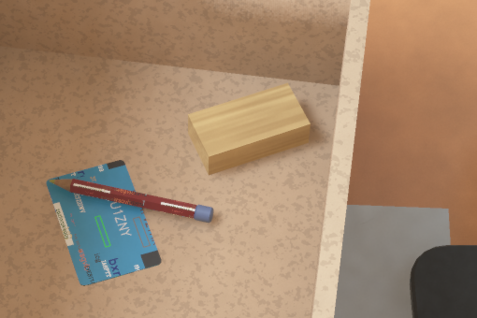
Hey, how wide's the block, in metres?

0.042 m

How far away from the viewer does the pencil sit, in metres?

0.909 m

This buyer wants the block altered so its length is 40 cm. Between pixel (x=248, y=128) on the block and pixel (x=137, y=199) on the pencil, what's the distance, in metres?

0.088 m

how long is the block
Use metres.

0.075 m

